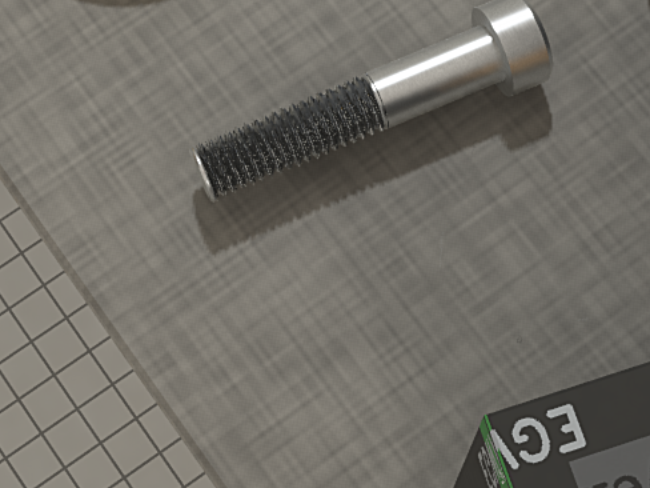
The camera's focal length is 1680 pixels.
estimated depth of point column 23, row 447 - 144 cm
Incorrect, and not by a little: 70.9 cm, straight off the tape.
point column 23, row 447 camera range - 70.9 cm
